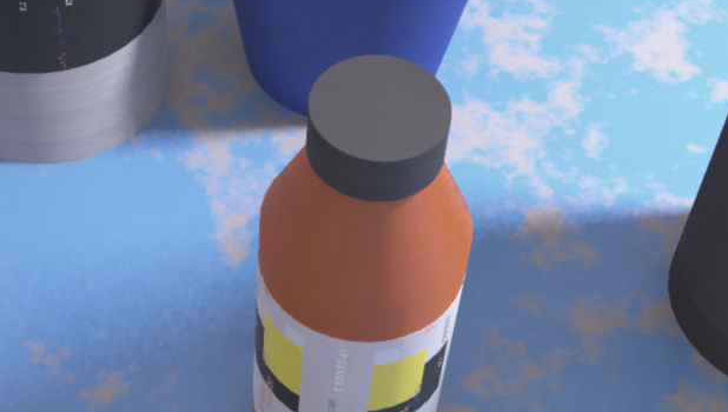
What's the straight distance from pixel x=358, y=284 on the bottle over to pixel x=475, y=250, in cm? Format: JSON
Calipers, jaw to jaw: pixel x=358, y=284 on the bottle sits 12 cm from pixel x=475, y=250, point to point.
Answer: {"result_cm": 12}
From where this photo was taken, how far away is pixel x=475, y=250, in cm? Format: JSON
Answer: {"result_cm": 41.9}
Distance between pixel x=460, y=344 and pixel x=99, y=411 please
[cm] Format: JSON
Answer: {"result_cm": 9.3}
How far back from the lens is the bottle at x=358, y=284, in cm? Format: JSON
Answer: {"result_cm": 30.3}
